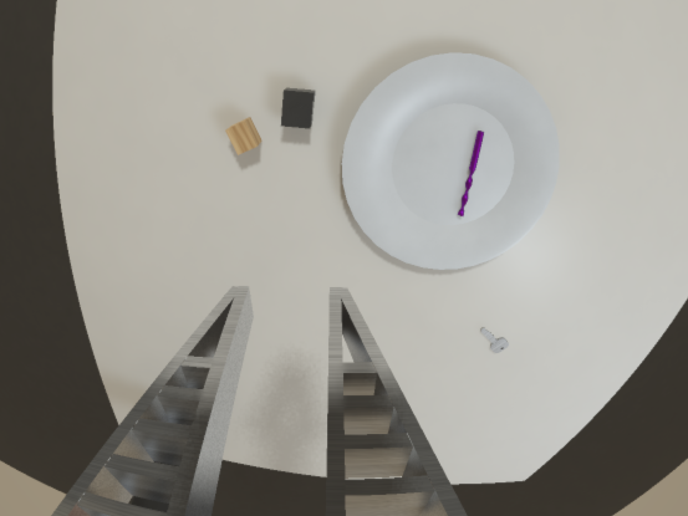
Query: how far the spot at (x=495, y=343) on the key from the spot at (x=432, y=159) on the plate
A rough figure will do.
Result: 10 inches
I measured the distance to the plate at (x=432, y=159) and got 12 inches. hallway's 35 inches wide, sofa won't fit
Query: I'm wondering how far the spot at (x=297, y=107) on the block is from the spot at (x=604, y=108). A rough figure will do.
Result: 11 inches
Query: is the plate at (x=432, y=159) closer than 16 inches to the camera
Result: yes
